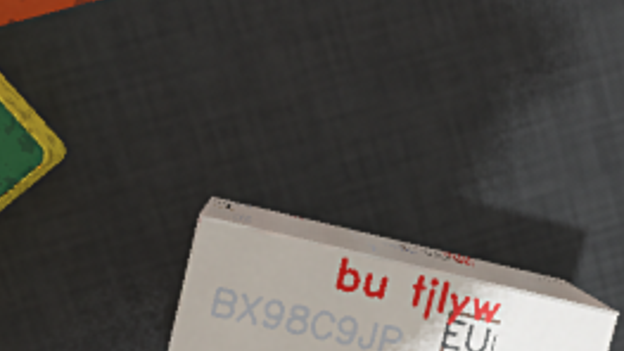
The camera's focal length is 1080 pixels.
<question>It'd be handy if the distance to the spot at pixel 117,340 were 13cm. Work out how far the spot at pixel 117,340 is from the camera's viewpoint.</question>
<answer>29cm</answer>
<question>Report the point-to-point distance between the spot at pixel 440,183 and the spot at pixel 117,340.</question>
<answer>9cm</answer>
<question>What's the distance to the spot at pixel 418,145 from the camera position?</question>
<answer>29cm</answer>
